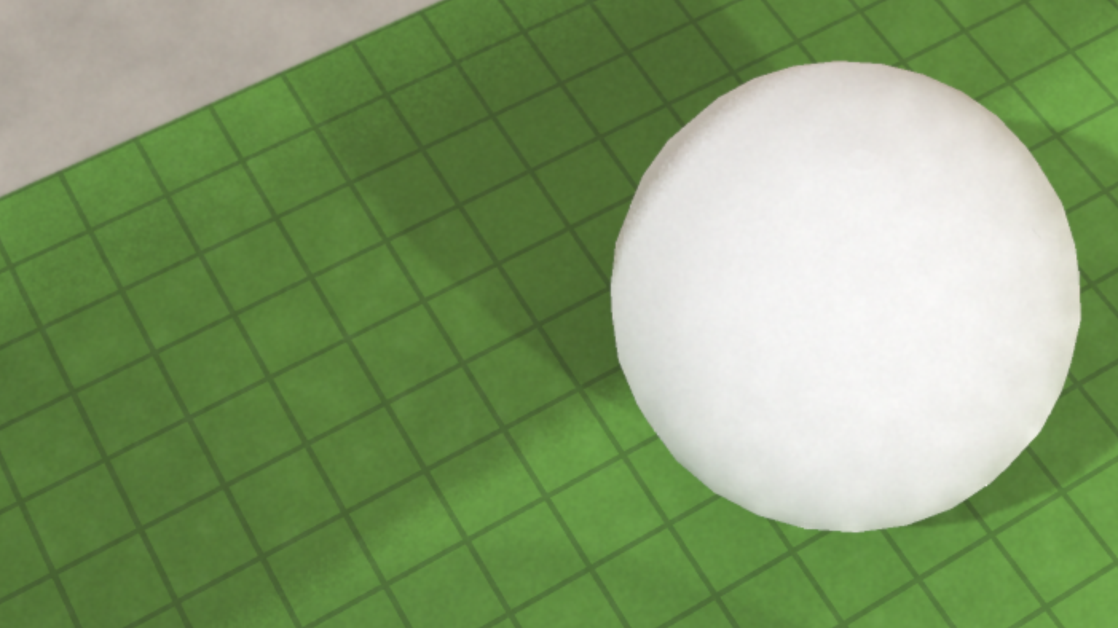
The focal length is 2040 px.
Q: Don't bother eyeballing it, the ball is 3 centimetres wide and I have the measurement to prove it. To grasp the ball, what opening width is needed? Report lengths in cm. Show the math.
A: True span = 3.0 cm, as given
So the width is 3.0 cm.
